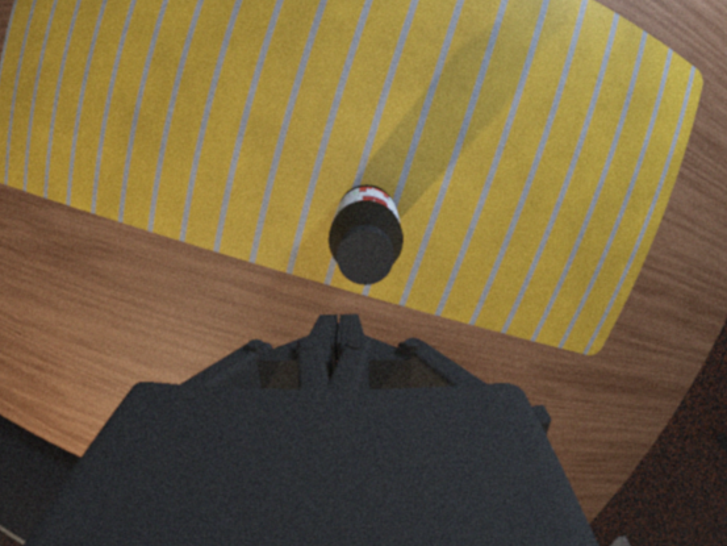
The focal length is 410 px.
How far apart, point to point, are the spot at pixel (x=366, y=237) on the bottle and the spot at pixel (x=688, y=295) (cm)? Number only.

37

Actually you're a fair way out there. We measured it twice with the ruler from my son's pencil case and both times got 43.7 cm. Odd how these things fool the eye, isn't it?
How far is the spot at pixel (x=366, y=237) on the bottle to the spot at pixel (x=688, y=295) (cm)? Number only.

43.7

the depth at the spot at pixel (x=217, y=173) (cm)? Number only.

36.1

